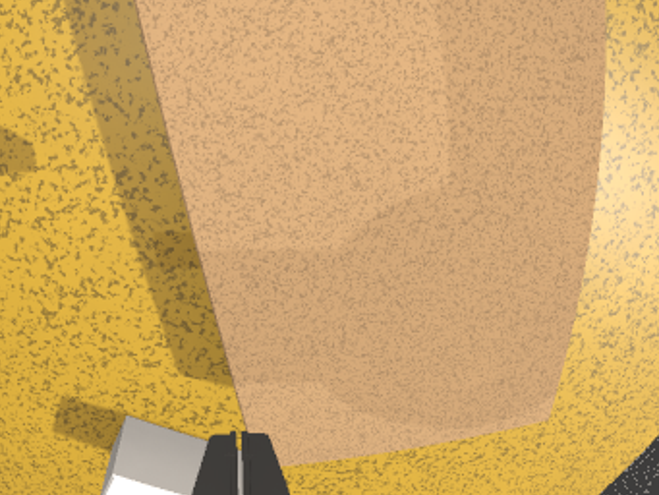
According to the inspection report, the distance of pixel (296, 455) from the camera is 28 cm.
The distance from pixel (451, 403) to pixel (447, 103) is 16 cm.
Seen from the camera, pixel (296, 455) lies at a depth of 28 cm.
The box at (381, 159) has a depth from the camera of 20 cm.
